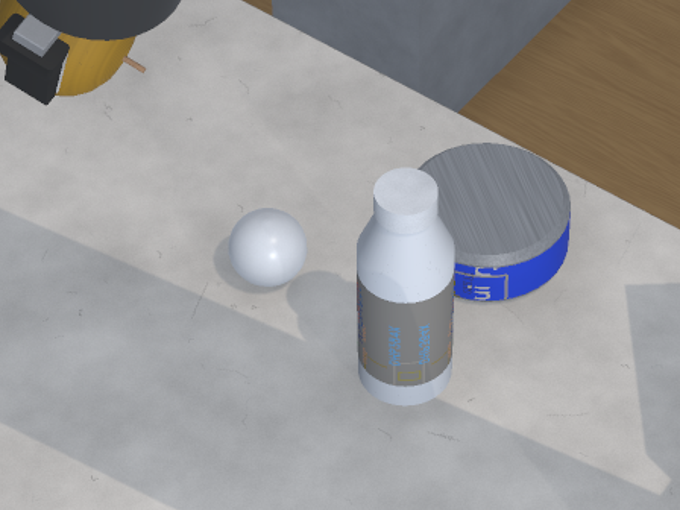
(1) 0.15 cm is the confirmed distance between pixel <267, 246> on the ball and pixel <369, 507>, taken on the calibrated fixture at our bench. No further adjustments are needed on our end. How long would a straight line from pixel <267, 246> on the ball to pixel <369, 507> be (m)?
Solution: About 0.15 m, going by the photo. Is 0.15 cm a typo?
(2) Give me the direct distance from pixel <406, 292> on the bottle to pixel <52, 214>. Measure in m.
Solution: approximately 0.24 m
